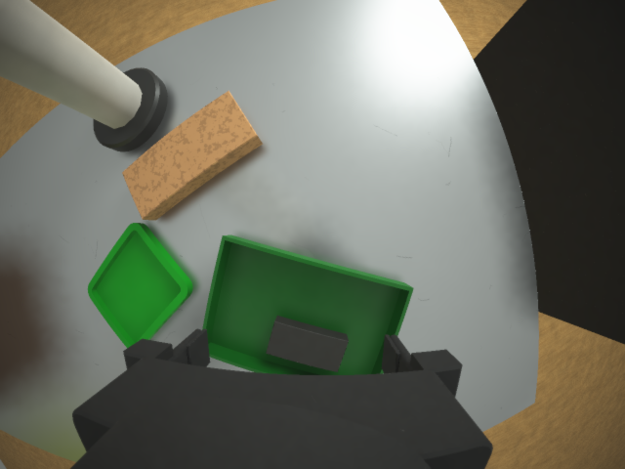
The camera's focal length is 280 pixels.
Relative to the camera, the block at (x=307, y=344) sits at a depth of 213 mm.
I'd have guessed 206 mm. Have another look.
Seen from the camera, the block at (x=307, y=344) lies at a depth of 213 mm.
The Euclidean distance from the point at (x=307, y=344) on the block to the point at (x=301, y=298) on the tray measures 39 mm.
